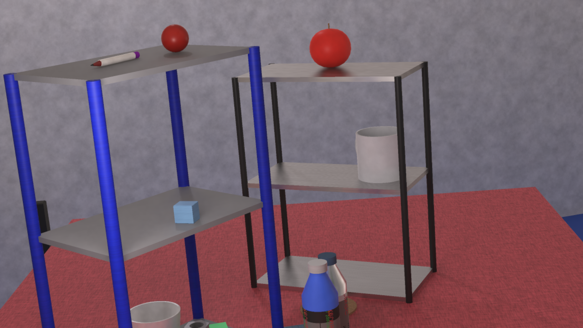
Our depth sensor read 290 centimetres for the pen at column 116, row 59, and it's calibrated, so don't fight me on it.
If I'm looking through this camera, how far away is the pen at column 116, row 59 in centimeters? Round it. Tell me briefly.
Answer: The pen at column 116, row 59 sits 290 centimetres from the camera.
